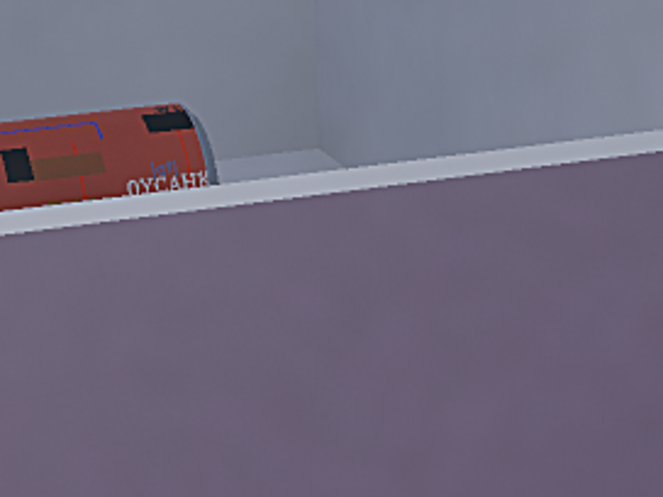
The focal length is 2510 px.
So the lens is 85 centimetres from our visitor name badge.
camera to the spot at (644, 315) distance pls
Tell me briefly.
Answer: About 49.1 centimetres.
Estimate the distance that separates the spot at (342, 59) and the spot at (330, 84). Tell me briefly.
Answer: Roughly 2.2 centimetres in a straight line.
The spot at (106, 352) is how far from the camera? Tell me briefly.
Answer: 45.4 centimetres from the camera.
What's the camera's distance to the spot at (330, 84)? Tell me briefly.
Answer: That's 107.7 centimetres.
